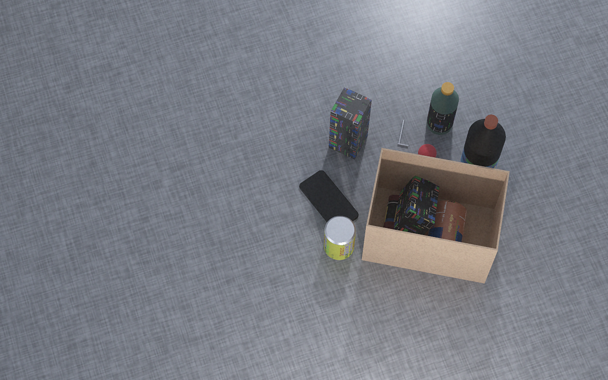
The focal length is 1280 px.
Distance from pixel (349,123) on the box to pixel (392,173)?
~0.16 m
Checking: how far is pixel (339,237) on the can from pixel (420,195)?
approx 0.22 m
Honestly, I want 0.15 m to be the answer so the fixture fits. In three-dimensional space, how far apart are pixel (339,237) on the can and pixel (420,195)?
About 0.22 m, straight-line.
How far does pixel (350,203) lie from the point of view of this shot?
It's about 3.14 m away.
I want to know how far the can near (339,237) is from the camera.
It's roughly 2.99 m from the lens.
